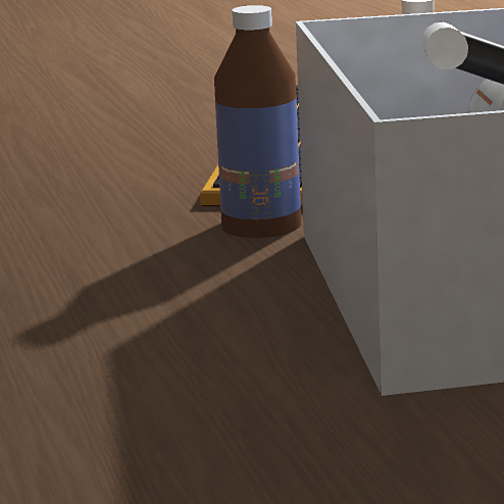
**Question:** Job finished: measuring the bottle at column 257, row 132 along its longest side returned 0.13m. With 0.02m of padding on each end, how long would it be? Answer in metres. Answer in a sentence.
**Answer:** It works out to 0.17m.

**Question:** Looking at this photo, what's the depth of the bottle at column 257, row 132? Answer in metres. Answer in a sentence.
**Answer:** The camera sees the bottle at column 257, row 132 at a depth of 0.9m.

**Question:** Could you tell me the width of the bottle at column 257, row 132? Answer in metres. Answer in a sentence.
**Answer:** The width across the bottle at column 257, row 132 works out to 0.04m.

